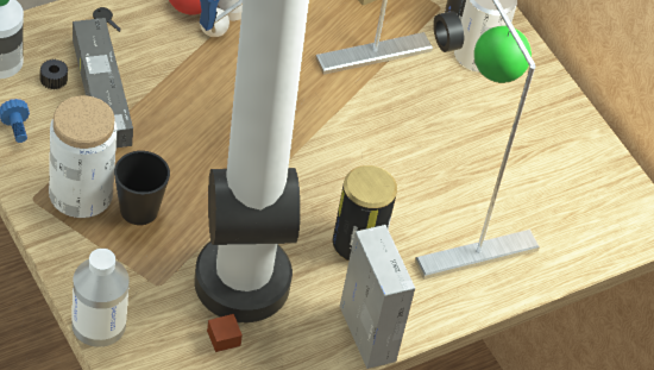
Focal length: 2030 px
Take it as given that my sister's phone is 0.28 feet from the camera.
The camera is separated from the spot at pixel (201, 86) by 8.8 feet.
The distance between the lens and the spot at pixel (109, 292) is 7.7 feet.
